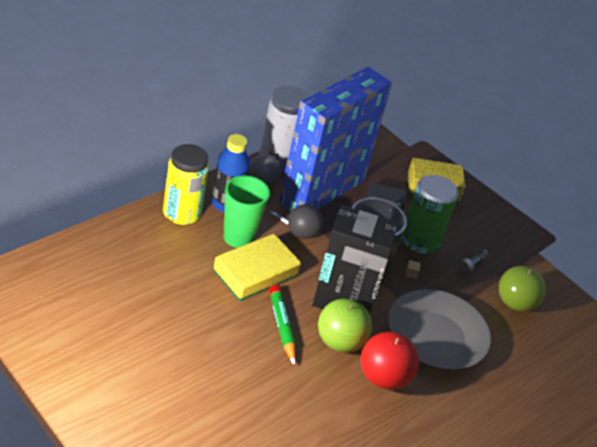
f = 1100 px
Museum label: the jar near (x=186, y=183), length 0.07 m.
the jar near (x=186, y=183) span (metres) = 0.07
